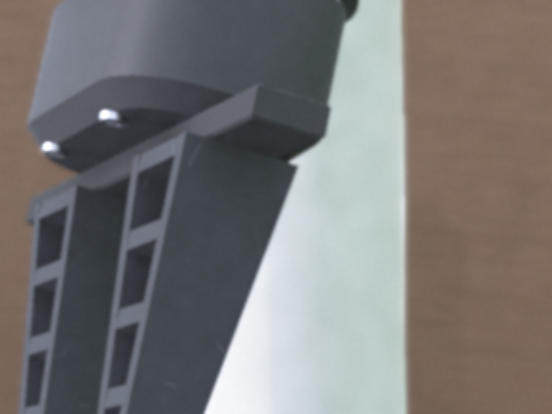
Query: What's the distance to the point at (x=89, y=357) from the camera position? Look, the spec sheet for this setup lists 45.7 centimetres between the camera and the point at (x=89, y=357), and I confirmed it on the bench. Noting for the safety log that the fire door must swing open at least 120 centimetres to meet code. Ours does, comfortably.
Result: 45.7 centimetres
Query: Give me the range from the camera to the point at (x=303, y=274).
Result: 71.4 centimetres
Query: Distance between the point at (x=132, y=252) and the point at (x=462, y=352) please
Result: 374.6 centimetres
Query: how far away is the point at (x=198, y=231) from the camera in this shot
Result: 40.9 centimetres
